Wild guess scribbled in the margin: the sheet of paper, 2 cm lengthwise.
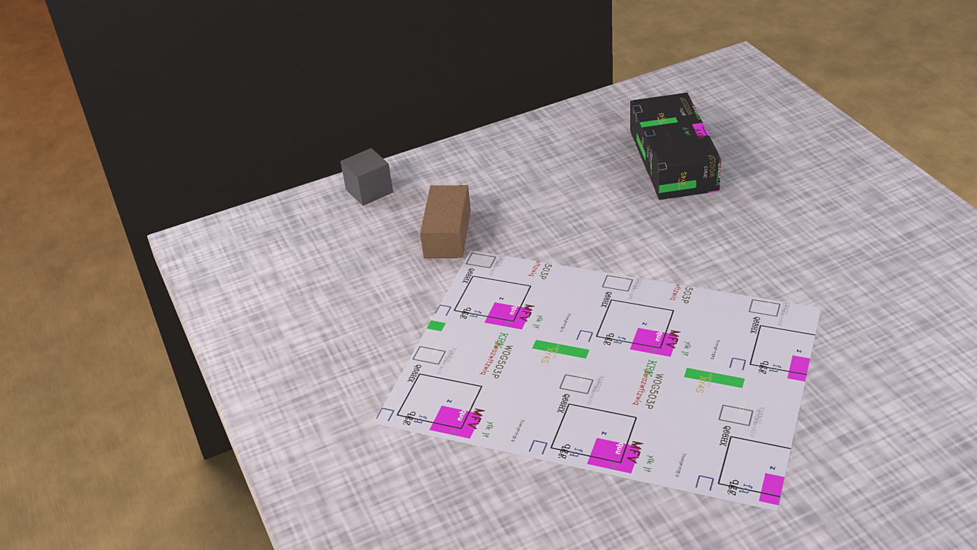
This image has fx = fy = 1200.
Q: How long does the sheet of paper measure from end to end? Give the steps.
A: Depth ≈ 92.1 cm
Opposite edges: (426, 329), (798, 409)
Span in pixels = sqrt((798 - 426)^2 + (409 - 329)^2) = 381 px
Real span = depth * span in pixels / focal length = 92.1 * 381 / 1200 = 29.2 cm
